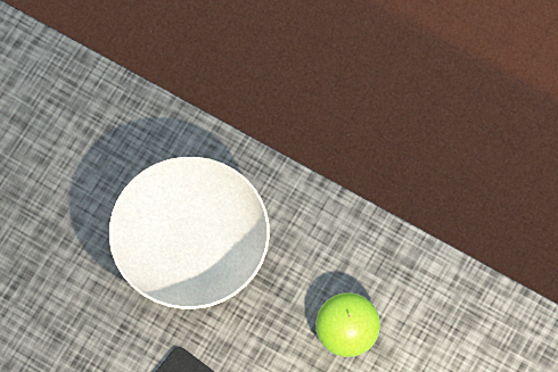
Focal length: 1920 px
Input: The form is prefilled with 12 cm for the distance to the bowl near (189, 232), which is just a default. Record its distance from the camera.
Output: I'd estimate 241 cm.
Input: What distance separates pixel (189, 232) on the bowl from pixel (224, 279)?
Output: I'd say 8 cm.
